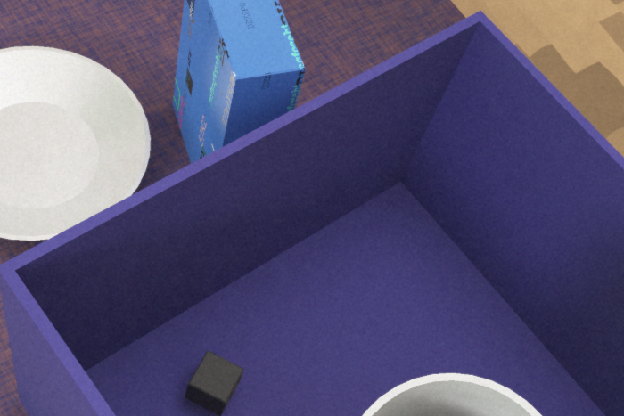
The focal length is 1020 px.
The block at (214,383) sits 58 centimetres from the camera.
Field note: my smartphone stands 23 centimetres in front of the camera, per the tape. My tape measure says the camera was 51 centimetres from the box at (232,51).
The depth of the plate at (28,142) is 62 centimetres.
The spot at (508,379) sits 60 centimetres from the camera.
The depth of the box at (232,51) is 51 centimetres.
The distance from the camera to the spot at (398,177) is 64 centimetres.
